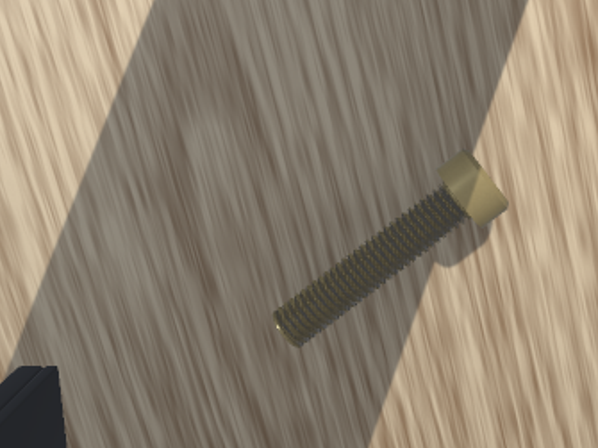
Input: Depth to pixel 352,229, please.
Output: Approximately 11.1in.
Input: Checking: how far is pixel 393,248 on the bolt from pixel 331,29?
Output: Approximately 3in.
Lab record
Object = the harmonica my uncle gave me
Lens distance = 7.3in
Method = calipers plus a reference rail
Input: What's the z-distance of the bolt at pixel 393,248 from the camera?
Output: Approximately 10.4in.
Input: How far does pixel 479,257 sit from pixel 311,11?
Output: Approximately 4in.
